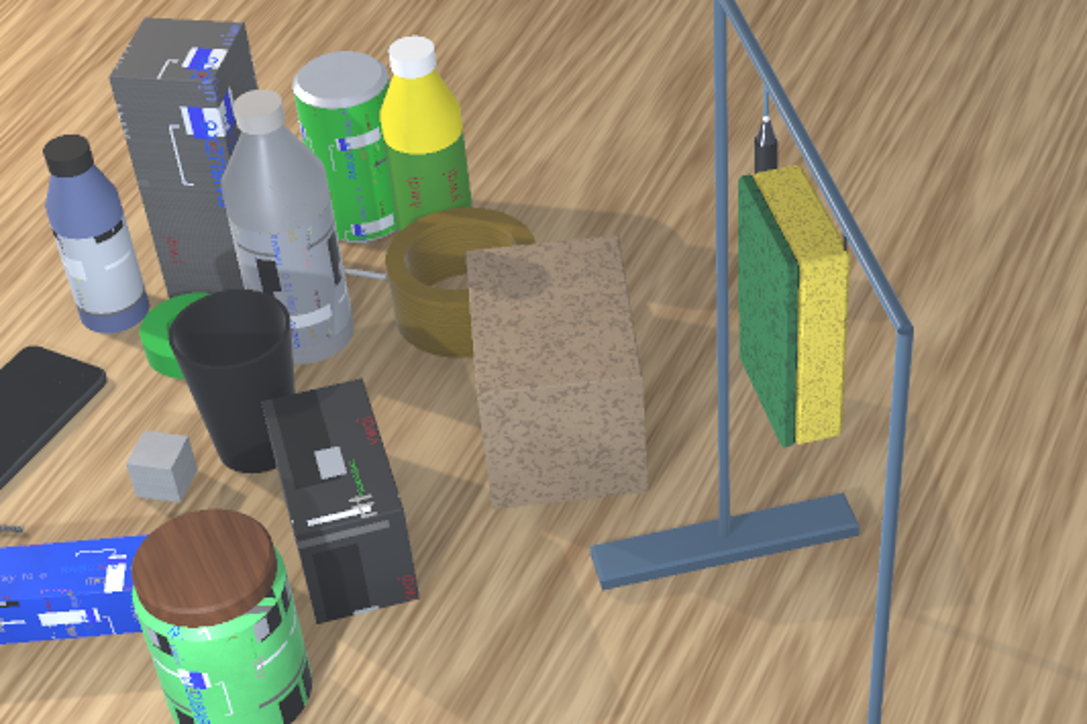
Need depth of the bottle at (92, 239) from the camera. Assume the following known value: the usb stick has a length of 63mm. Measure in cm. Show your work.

Physical size ≈ 14.3 cm
Edges: (62, 135), (120, 330)
Size in pixels = sqrt((120 - 62)^2 + (330 - 135)^2) = 203 px
Focal length ≈ 1970 px
Depth = focal length * physical size / size in pixels = 1970 * 14.3 / 203 = 138.8 cm
